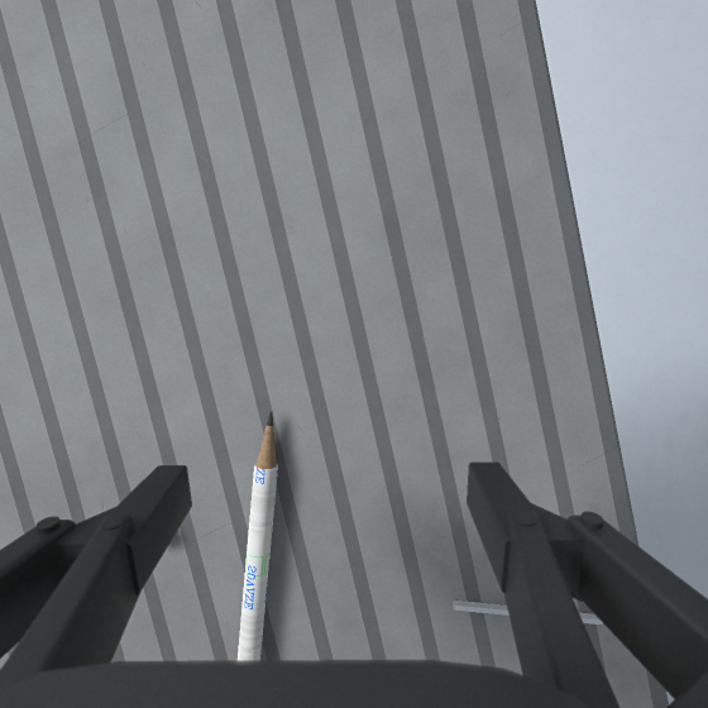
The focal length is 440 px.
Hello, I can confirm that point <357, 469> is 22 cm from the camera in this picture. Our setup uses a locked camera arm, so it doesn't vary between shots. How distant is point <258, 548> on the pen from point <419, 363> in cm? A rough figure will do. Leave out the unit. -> 12
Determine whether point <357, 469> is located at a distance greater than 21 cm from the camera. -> yes
